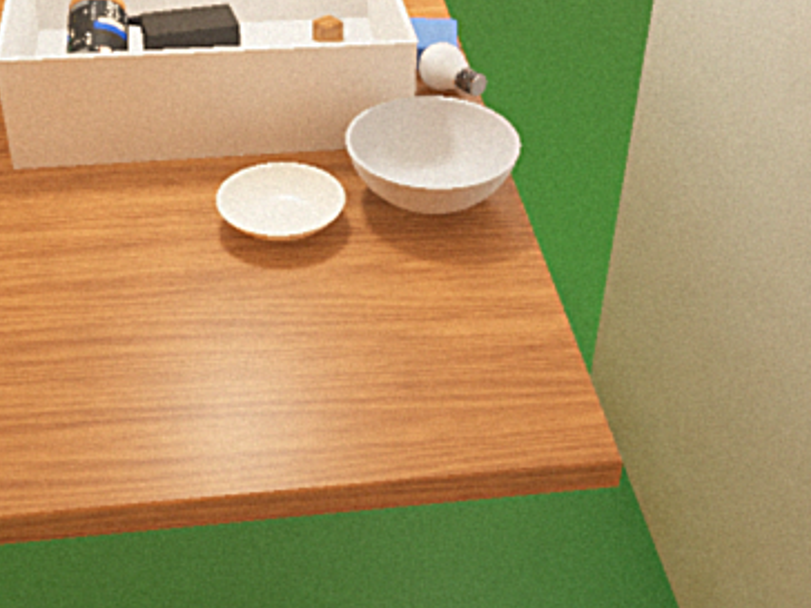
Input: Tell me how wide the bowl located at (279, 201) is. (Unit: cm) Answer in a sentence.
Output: Edge to edge, the bowl located at (279, 201) spans 11.7cm.
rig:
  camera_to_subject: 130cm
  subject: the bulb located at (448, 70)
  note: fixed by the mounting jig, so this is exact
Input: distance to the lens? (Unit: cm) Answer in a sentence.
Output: The distance between the lens and the bulb located at (448, 70) is 130cm.
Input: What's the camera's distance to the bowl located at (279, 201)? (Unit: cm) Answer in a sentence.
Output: The distance from the camera to the bowl located at (279, 201) is 114cm.
